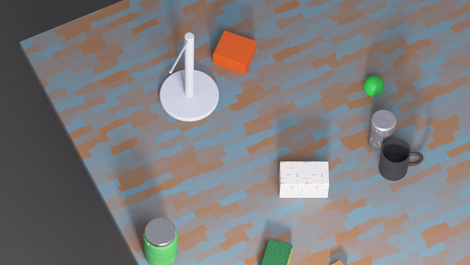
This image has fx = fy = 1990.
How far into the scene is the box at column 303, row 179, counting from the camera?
5.13 metres.
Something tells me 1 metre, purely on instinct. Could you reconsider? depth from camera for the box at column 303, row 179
5.13 metres.
